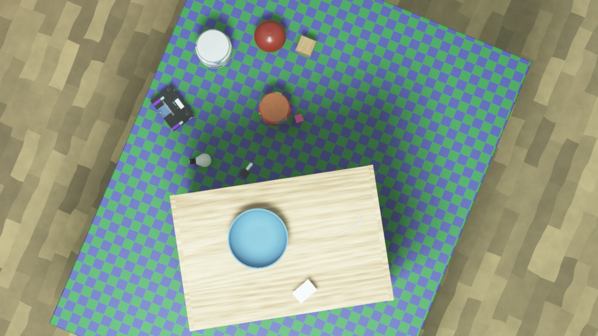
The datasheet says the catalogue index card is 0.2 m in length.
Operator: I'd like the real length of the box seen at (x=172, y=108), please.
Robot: 0.09 m
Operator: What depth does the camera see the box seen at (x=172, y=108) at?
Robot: 3.87 m
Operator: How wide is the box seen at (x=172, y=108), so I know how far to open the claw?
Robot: 0.06 m
